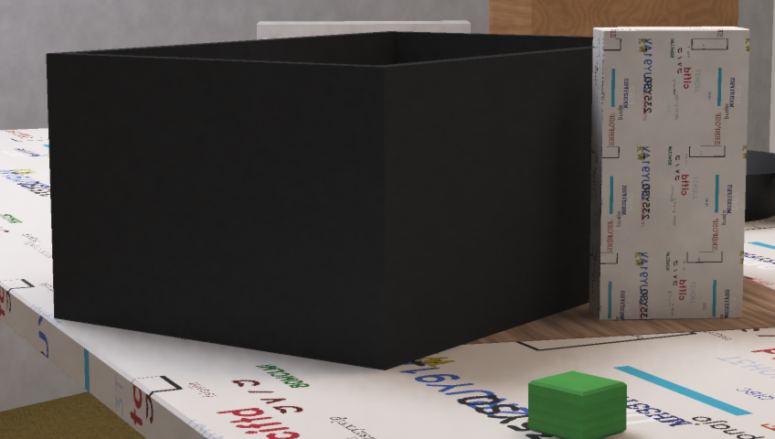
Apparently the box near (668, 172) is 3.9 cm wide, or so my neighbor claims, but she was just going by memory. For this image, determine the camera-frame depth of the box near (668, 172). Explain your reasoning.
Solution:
True size: about 9.6 cm
Edge pixels: (591, 172), (745, 174)
Size in the image = sqrt((745 - 591)^2 + (174 - 172)^2) = 154 px
Focal length: about 1790 px
Distance from the camera = focal length * true size / size in the image = 1790 * 9.6 / 154 = 111.6 cm
